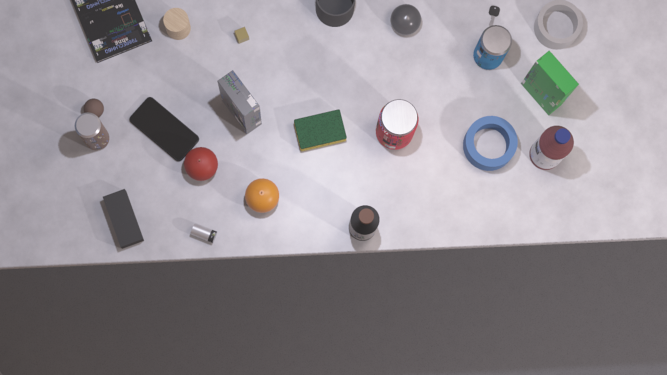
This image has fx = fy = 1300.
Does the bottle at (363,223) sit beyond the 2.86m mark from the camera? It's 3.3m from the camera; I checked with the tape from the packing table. Yes.
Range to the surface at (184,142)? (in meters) 3.51m.
